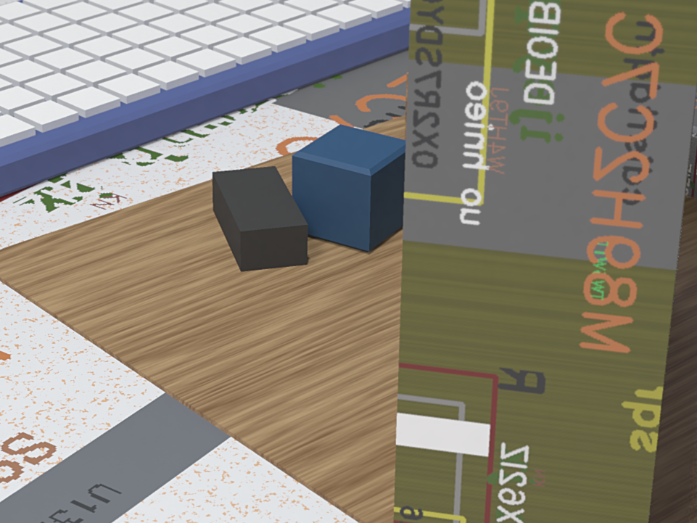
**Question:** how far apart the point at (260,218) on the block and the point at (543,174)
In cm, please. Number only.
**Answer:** 21.4

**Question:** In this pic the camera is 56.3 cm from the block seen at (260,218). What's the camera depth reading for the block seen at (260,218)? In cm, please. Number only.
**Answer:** 56.3

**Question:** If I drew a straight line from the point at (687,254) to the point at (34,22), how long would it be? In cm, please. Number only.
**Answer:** 28.8

